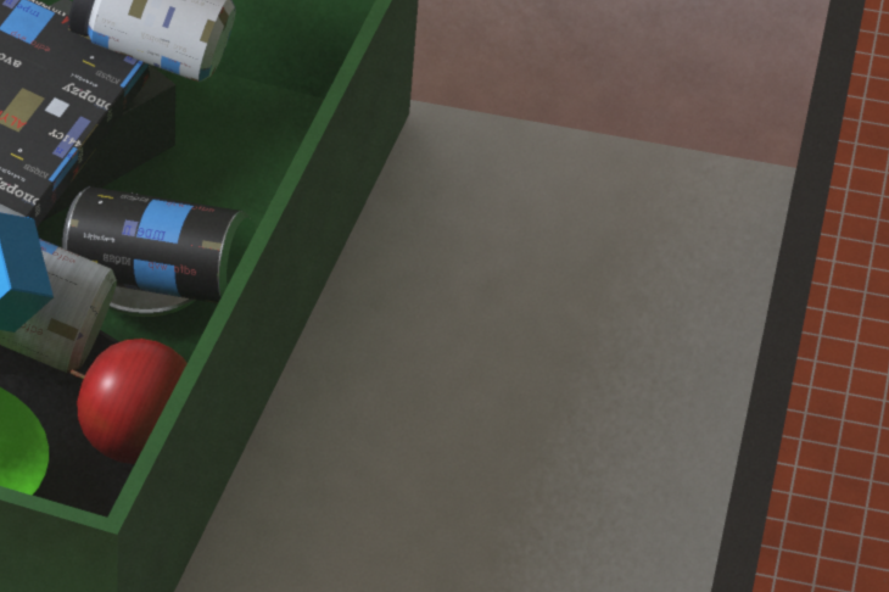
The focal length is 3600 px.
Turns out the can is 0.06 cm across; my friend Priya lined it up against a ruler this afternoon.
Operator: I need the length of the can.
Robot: 0.13 m
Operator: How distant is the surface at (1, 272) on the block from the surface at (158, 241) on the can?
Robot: 0.17 m
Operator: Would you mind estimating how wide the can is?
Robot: Roughly 0.06 m. The 0.06 cm figure must have the wrong number or unit.
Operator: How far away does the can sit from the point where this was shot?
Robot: 2.47 m
